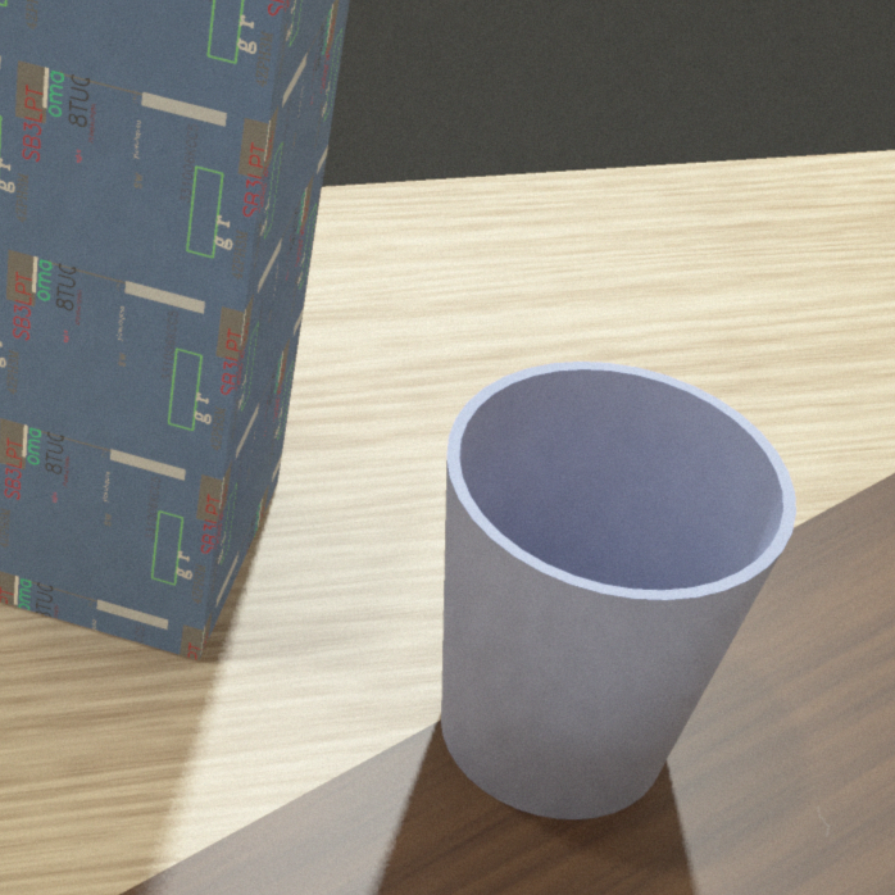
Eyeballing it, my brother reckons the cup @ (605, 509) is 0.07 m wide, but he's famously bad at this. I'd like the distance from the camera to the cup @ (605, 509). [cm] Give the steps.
Real size: about 7.4 cm
Opposite edges: (445, 509), (720, 661)
Size in pixels = sqrt((720 - 445)^2 + (661 - 509)^2) = 314 px
Focal length: about 2500 px
Depth = focal length * real size / size in pixels = 2500 * 7.4 / 314 = 58.9 cm
